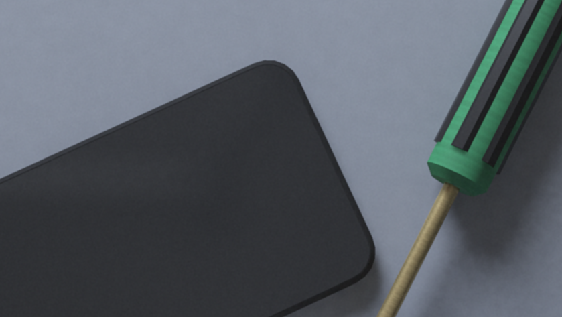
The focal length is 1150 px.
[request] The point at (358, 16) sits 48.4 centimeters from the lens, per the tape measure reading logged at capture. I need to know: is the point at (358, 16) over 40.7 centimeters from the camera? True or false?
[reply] true
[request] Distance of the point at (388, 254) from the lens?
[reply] about 47.3 centimeters
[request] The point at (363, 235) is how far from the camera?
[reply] about 46.4 centimeters
